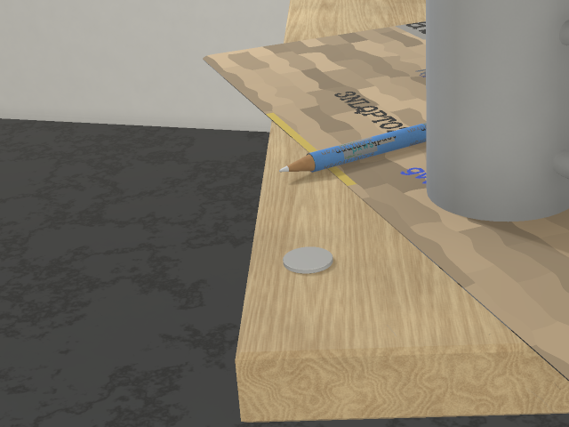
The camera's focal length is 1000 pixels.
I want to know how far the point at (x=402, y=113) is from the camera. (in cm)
55.9 cm
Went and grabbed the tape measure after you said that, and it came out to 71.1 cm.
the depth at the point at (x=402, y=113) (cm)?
71.1 cm
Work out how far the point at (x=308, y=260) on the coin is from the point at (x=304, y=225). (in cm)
4.7 cm
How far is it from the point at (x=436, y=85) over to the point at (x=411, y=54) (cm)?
32.1 cm
